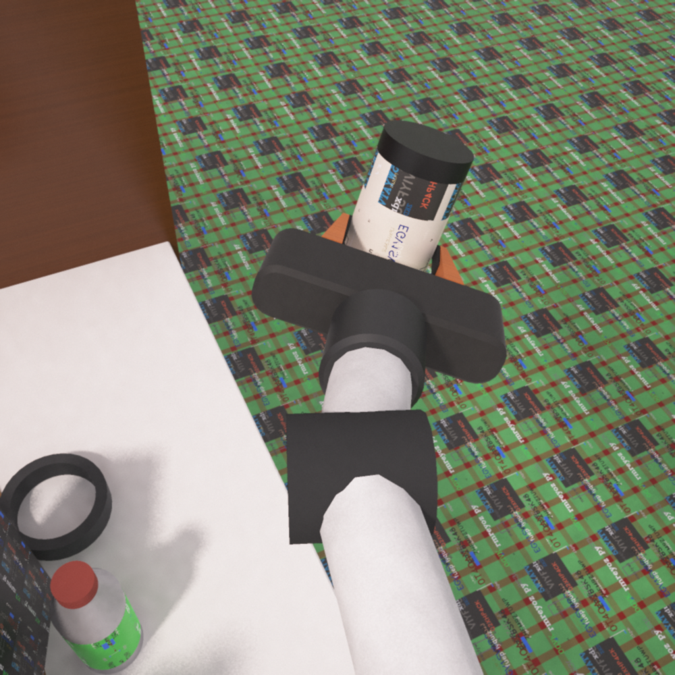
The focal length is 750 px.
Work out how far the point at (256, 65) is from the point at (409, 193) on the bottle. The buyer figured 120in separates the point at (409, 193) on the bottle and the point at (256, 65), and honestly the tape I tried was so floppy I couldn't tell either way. 96.9in.
